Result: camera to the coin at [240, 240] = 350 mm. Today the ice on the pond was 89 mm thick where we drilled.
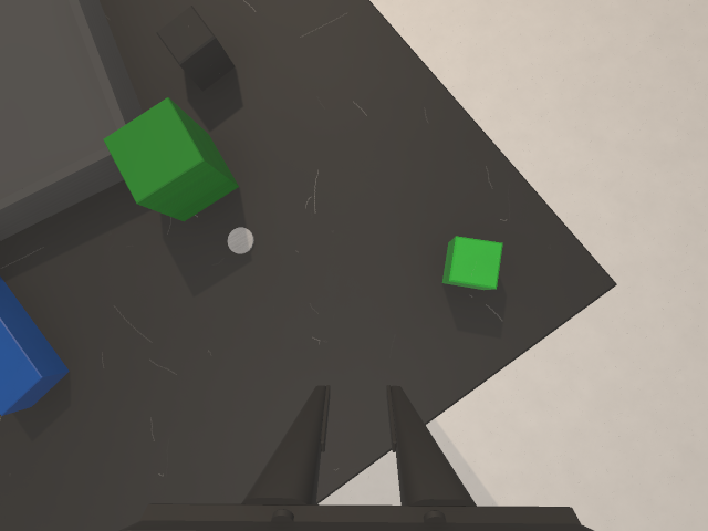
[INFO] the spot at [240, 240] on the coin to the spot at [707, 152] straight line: 1645 mm
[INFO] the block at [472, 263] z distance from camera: 288 mm
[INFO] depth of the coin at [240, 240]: 350 mm
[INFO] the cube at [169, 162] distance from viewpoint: 292 mm
